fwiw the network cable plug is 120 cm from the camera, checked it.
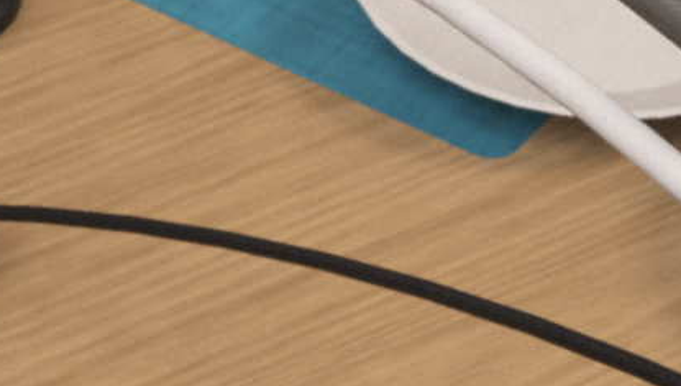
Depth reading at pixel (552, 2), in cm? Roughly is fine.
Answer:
I'd estimate 74 cm.
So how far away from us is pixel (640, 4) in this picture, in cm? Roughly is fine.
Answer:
Approximately 35 cm.
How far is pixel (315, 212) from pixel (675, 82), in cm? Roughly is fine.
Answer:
~11 cm
